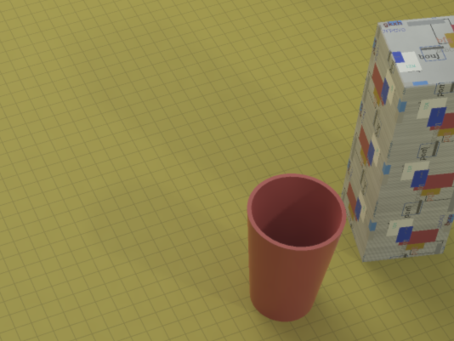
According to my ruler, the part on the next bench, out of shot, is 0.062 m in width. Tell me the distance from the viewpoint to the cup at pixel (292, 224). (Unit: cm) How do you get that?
True size ~ 6.1 cm
Edges: (248, 247), (335, 247)
Apparent size = 335 - 248 = 87 px
Focal length ~ 1330 px
Distance = focal length * true size / apparent size = 1330 * 6.1 / 87 = 93.3 cm
